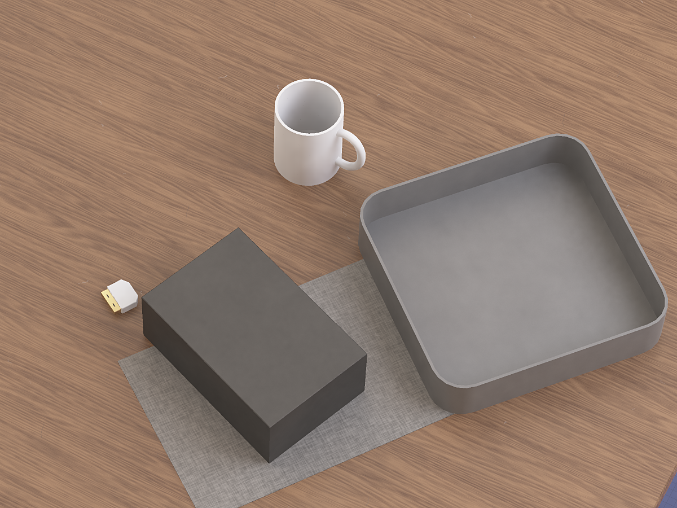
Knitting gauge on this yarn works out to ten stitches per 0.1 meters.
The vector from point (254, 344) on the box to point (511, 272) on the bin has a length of 0.3 meters.
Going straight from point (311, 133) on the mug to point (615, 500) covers 0.6 meters.
